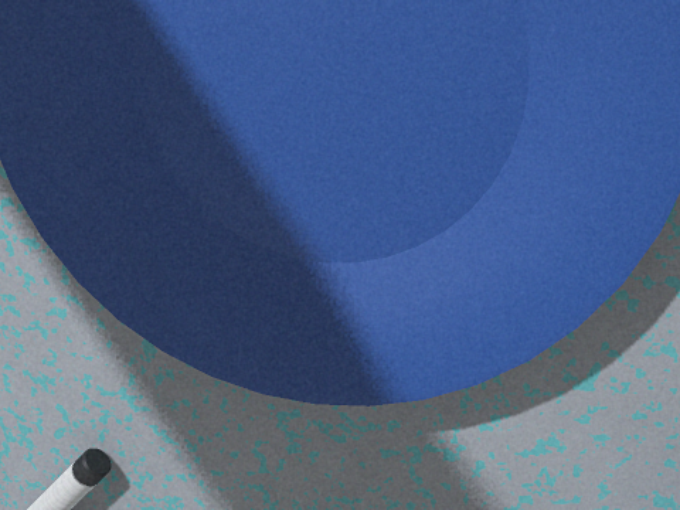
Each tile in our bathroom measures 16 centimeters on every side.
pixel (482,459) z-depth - 30 centimeters
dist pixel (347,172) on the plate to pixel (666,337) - 13 centimeters
